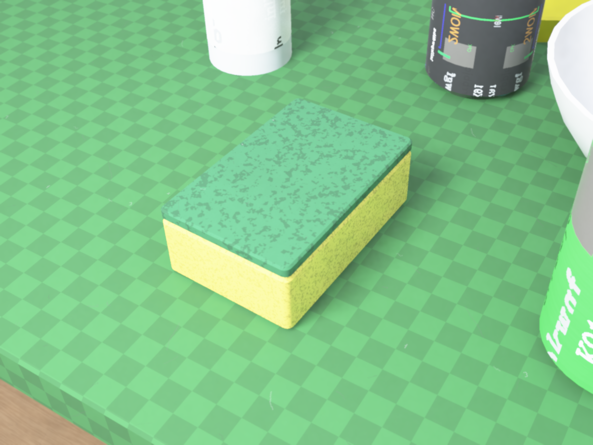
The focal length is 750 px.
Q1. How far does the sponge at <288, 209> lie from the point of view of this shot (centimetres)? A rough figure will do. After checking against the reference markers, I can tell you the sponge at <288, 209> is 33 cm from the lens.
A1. 33 cm

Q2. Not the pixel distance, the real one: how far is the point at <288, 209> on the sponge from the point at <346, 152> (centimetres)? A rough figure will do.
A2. roughly 5 cm

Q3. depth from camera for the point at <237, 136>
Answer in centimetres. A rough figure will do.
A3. roughly 44 cm

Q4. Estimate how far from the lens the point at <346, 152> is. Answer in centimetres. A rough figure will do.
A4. roughly 36 cm

